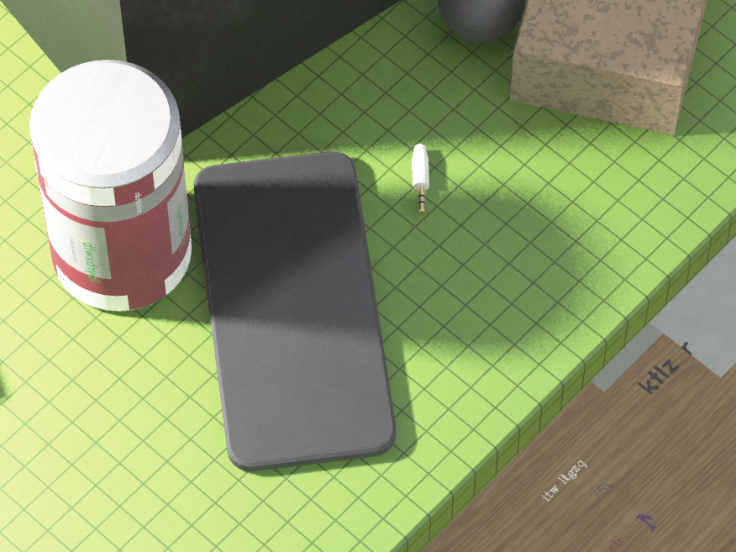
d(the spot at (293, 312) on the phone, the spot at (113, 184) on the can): 0.13 metres.
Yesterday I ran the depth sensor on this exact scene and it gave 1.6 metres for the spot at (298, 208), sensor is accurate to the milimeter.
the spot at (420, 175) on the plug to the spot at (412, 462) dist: 0.16 metres.
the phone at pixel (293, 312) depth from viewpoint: 1.57 metres.
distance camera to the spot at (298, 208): 1.6 metres.
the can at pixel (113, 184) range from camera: 1.47 metres.
